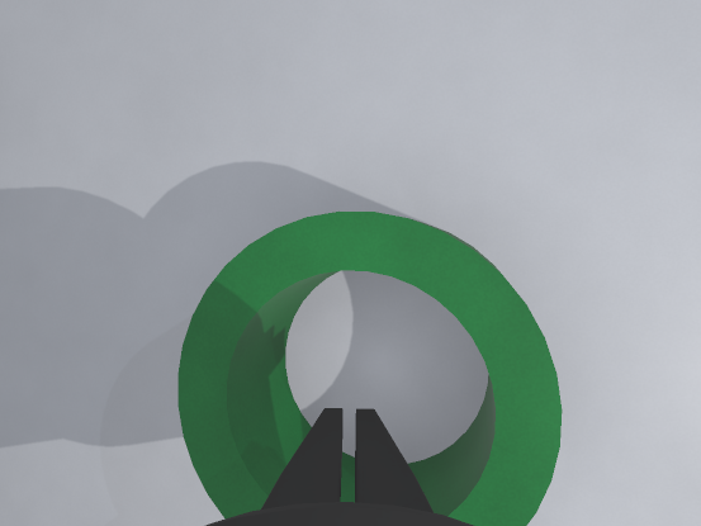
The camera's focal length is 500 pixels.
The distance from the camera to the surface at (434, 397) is 0.179 m.
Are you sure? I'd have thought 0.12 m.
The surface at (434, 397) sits 0.179 m from the camera.
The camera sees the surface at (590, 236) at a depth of 0.164 m.
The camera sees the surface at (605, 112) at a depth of 0.161 m.
